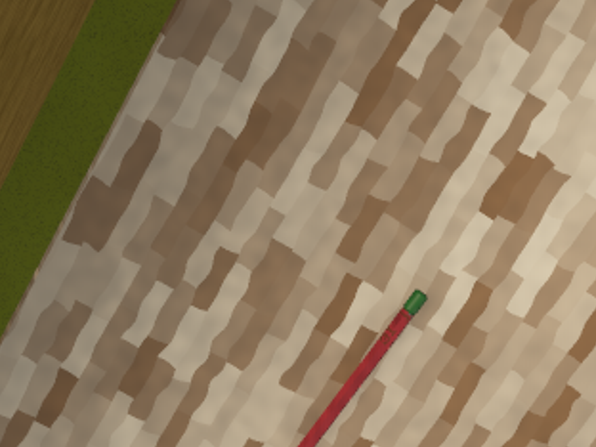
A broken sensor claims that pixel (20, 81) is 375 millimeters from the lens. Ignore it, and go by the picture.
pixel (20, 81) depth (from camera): 1046 millimeters
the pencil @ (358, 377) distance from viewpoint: 370 millimeters
